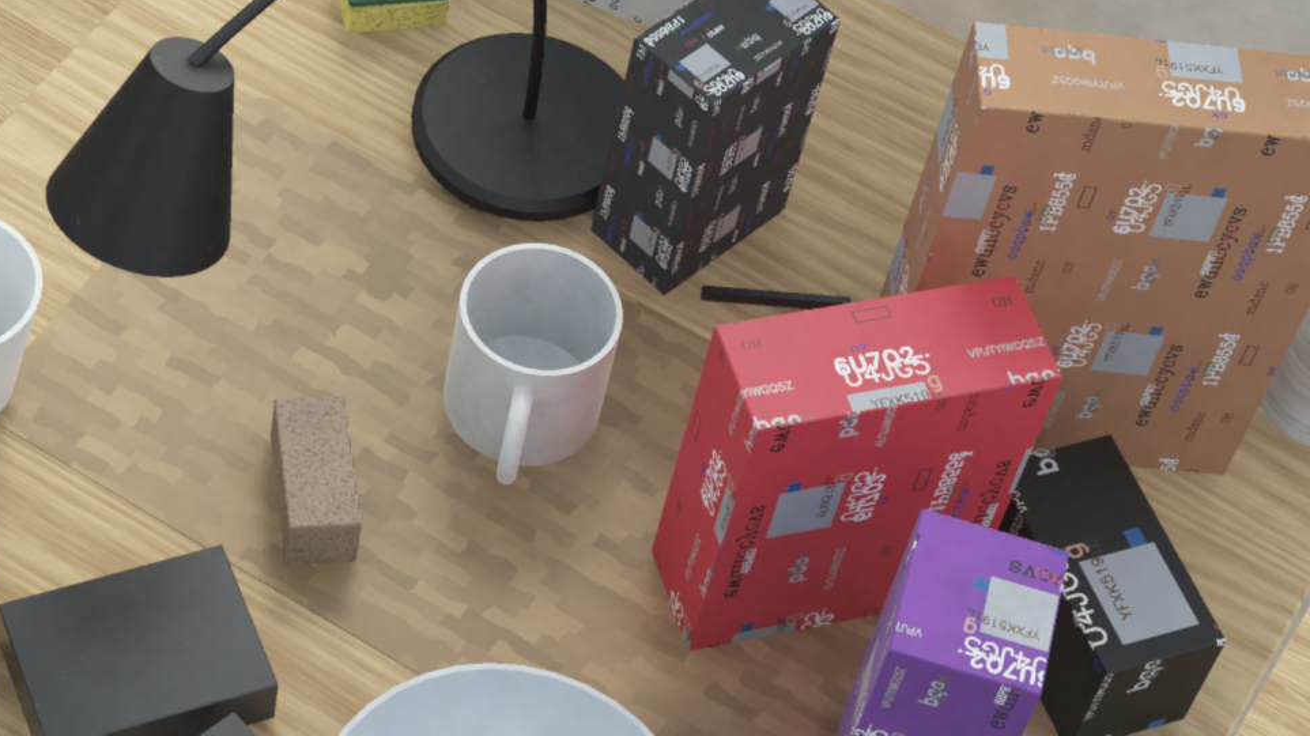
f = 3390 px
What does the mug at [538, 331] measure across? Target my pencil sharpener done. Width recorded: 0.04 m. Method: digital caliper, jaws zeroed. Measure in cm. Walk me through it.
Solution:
Distance: about 171.5 cm
Edges: (452, 346), (607, 383)
Span in pixels = sqrt((607 - 452)^2 + (383 - 346)^2) = 159 px
Physical span = distance * span in pixels / focal length = 171.5 * 159 / 3390 = 8.0 cm
